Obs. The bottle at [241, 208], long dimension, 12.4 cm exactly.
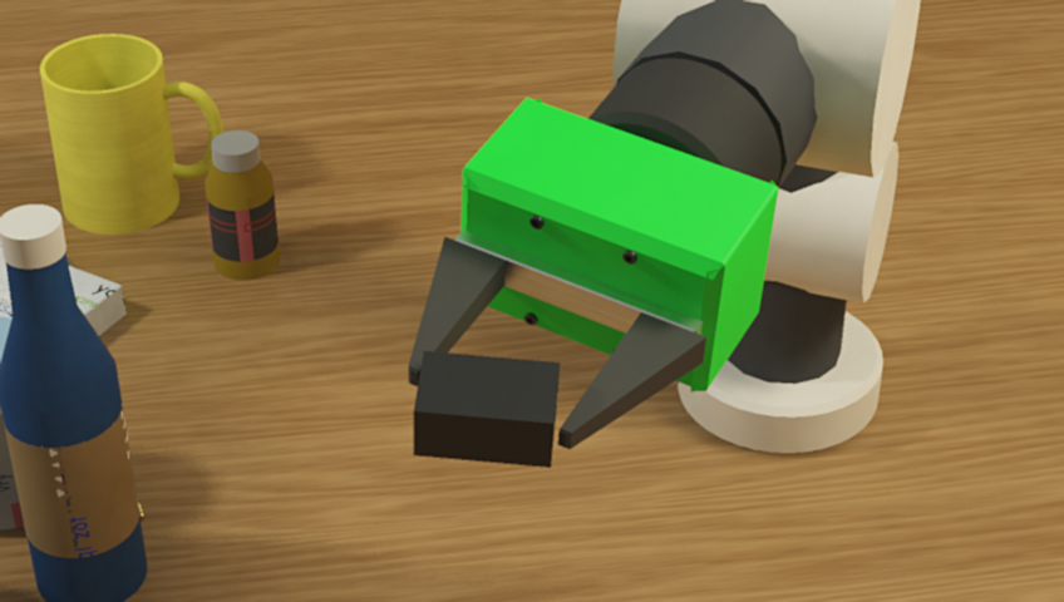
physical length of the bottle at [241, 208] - 12.4 cm
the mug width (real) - 13.9 cm
